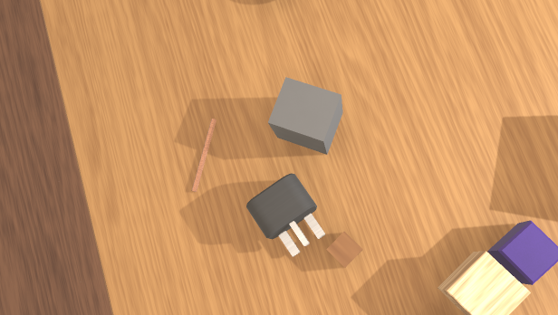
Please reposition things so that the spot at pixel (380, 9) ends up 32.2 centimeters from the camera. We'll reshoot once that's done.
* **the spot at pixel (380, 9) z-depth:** 38.7 centimeters
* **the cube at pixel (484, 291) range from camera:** 30.2 centimeters
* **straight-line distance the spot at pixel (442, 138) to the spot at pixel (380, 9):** 11.1 centimeters
